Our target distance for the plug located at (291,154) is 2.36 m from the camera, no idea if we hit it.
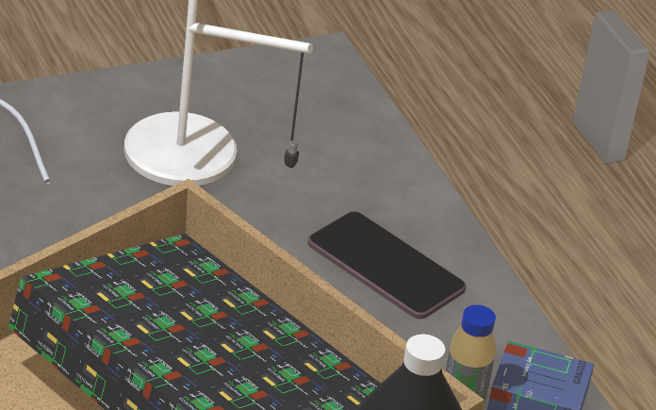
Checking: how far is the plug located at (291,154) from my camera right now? 2.39 m
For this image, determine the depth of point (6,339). 2.22 m
